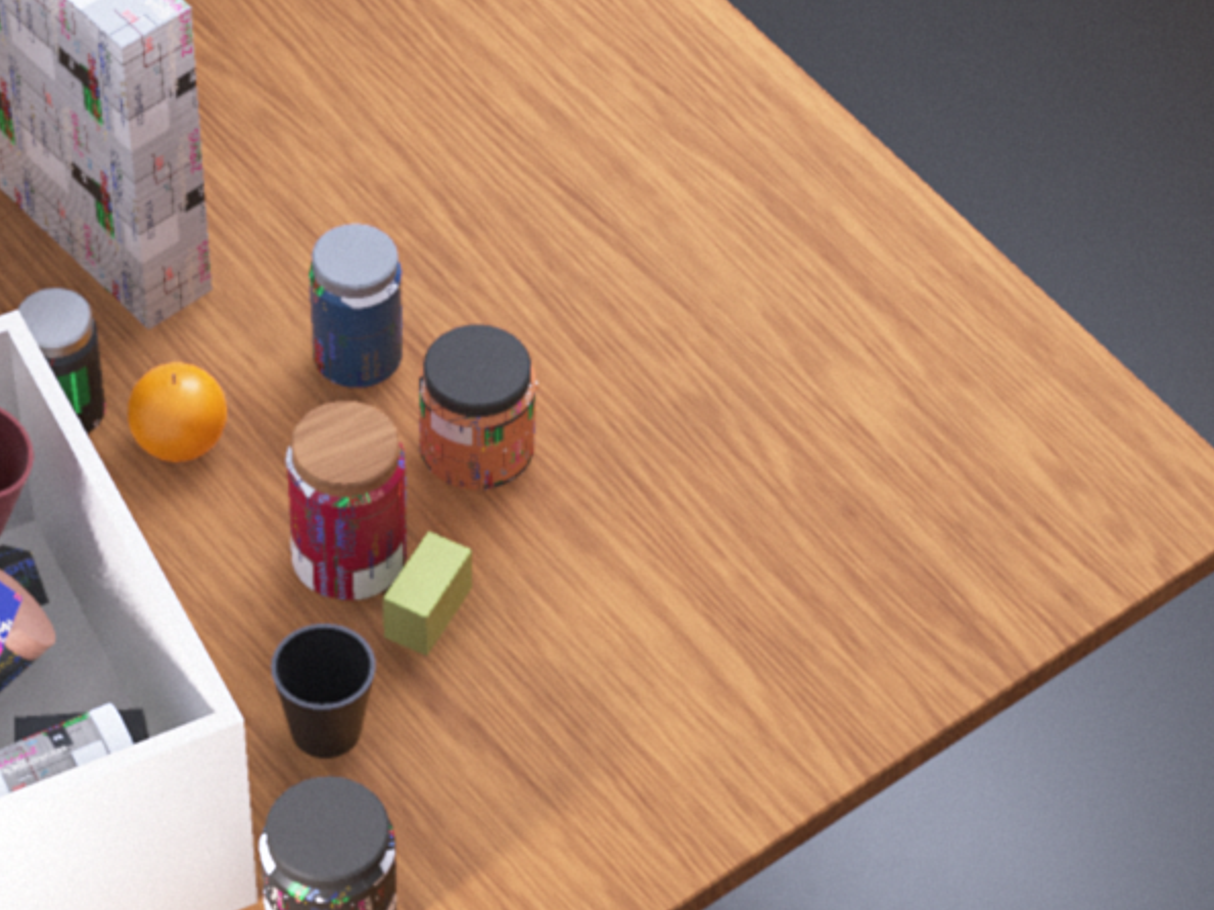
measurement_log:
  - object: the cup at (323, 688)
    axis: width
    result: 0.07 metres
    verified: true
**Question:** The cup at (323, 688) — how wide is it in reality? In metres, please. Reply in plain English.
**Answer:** The physical width of the cup at (323, 688) comes out to 0.07 metres.

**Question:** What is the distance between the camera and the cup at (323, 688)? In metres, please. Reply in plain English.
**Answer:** The camera depth at the cup at (323, 688) is 3.11 metres.

